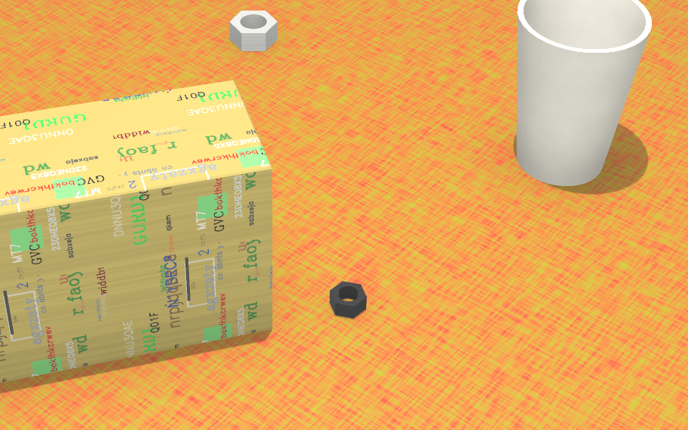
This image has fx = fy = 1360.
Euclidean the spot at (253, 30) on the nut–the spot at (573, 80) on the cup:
22.5cm
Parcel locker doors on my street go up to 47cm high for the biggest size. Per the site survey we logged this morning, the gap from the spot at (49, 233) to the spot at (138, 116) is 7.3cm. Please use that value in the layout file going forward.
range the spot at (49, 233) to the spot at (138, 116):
7.3cm
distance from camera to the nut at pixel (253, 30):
83cm
